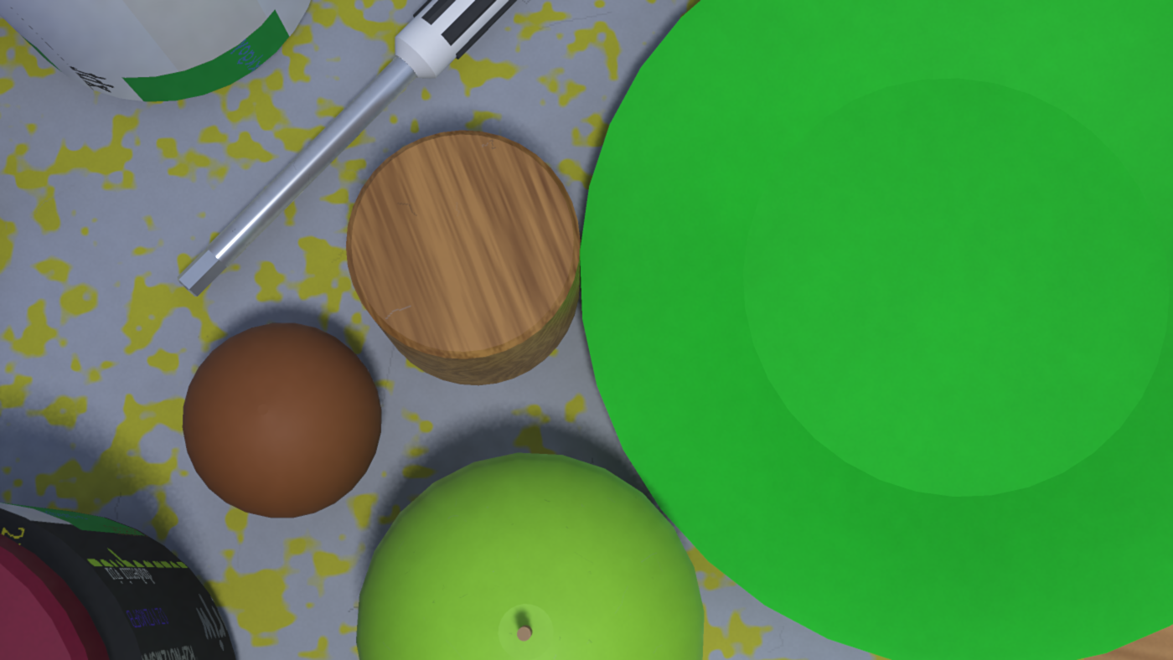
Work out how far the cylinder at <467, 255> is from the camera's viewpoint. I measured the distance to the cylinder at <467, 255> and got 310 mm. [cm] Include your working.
Depth = 31.0 cm (as stated)
No estimate is needed, so the answer is 31.0 cm.
